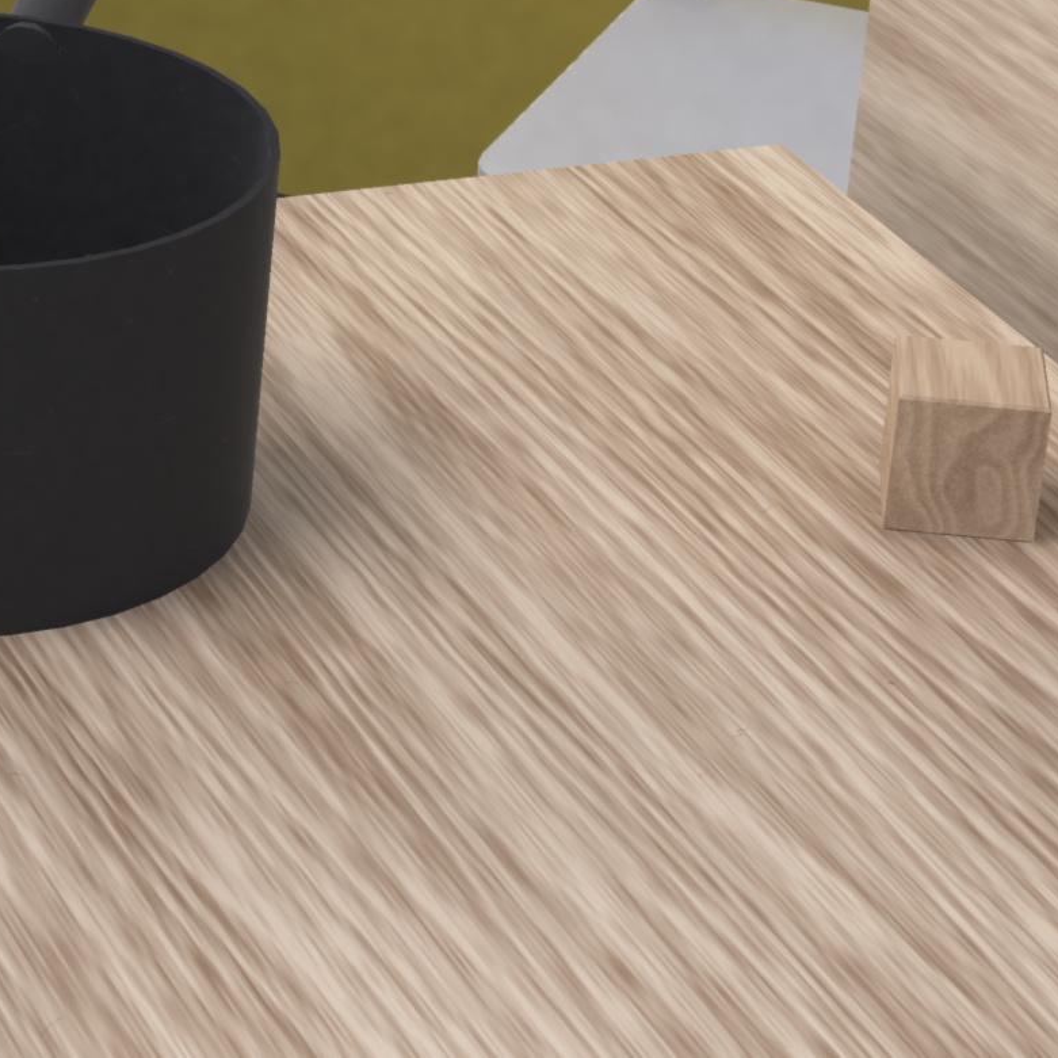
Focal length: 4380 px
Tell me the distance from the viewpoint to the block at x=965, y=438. Roughly 1.32 m.
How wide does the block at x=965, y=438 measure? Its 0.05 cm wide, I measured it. About 0.05 m, going by the photo. Is 0.05 cm a typo?
